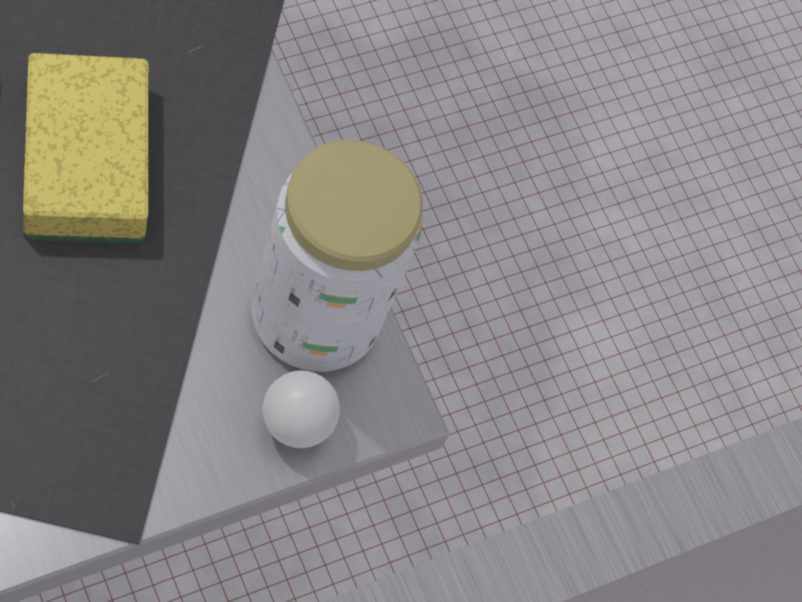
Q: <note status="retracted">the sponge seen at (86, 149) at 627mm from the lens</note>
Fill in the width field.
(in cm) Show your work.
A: Distance from the camera ≈ 101.7 cm
Edge pixels: (26, 146), (147, 150)
Size in the image = √((147 - 26)² + (150 - 146)²) = 121 px
Focal length ≈ 1780 px
Real size = distance from the camera × size in the image / focal length = 101.7 × 121 / 1780 = 6.9 cm
